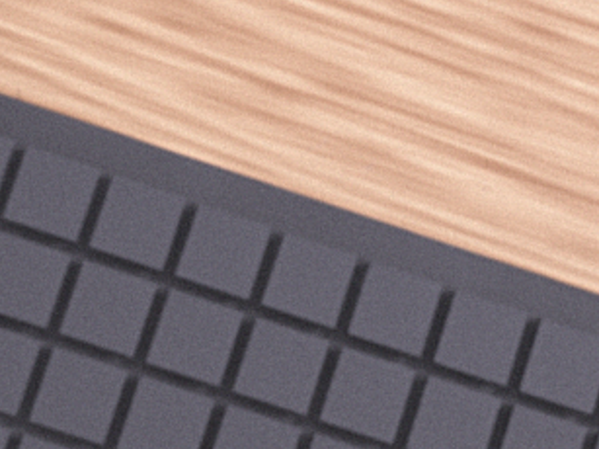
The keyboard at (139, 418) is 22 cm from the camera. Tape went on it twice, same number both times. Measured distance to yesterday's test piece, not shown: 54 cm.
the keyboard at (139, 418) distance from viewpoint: 22 cm
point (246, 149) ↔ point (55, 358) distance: 5 cm
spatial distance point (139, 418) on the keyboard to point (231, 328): 2 cm
